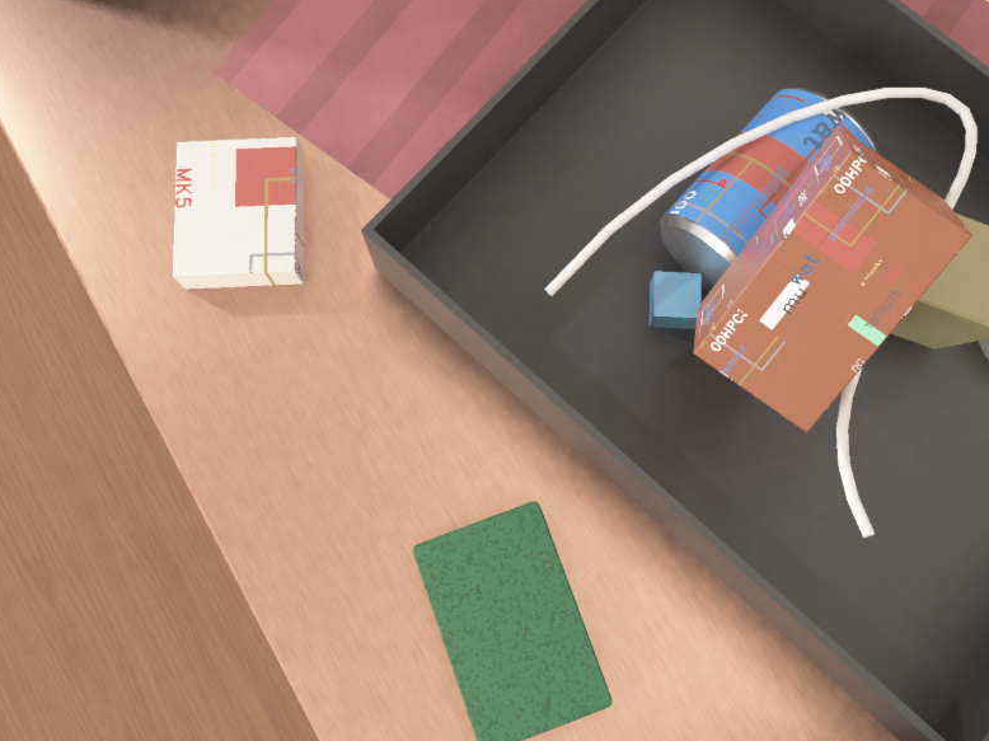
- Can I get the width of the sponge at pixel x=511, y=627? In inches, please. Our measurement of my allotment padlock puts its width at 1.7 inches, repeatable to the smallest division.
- 2.8 inches.
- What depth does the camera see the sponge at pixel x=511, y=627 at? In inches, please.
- 26 inches.
